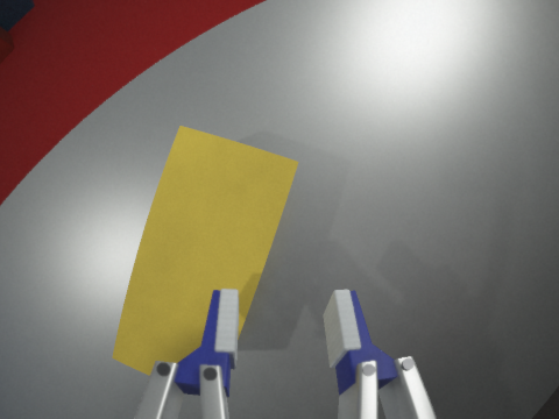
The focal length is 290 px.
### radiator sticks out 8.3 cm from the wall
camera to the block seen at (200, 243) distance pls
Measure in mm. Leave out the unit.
125

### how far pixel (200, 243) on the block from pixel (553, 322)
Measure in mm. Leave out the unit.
381

